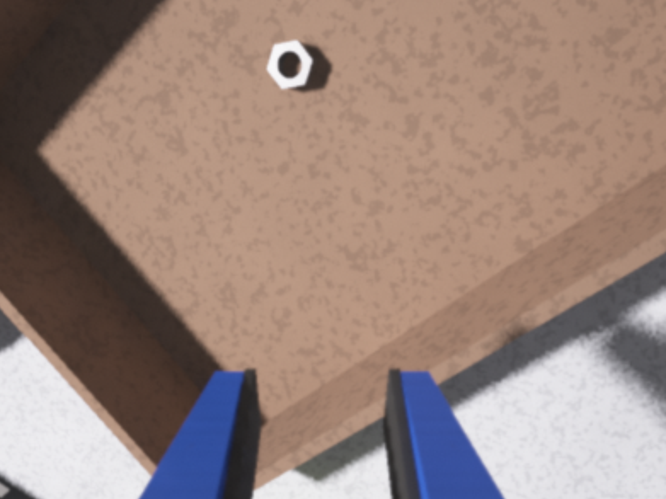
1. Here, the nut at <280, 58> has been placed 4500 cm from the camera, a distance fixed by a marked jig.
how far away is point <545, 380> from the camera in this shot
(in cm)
Around 18.7 cm.
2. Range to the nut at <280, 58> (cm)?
About 16.9 cm, going by the photo. Is 4500 cm a typo?
